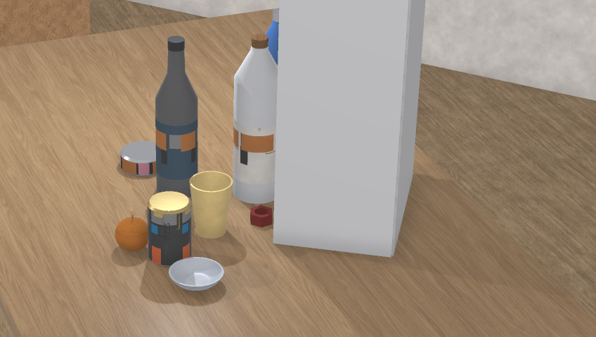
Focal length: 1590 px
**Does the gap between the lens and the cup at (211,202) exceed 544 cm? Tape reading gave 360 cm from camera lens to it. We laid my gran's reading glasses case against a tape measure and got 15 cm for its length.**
Nope

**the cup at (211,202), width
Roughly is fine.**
8 cm

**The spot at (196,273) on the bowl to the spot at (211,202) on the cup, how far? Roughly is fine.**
18 cm

